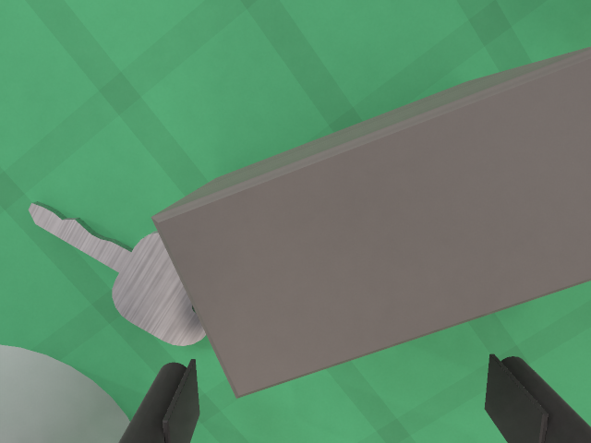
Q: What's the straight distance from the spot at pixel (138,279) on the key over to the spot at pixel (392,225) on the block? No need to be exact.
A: roughly 7 centimeters
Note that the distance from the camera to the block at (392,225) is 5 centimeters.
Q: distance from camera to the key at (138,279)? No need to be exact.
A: That's 9 centimeters.
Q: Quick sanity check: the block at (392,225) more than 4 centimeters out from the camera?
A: yes
